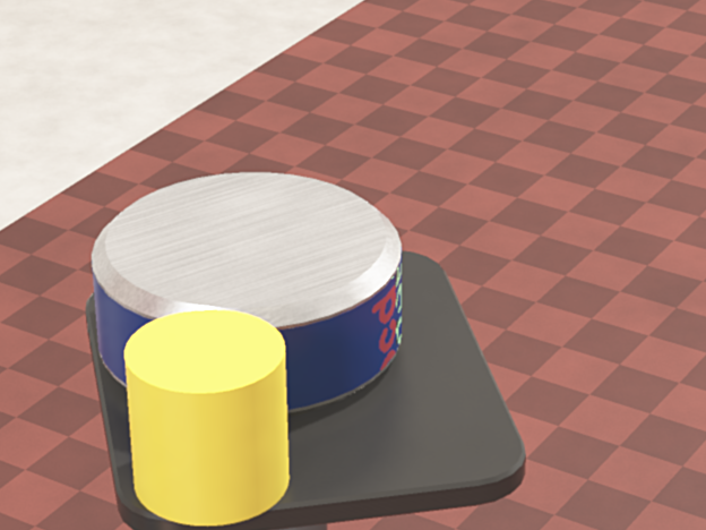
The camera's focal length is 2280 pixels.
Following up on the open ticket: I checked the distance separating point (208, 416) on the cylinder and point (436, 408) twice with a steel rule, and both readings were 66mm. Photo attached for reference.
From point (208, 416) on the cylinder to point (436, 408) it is 66mm.
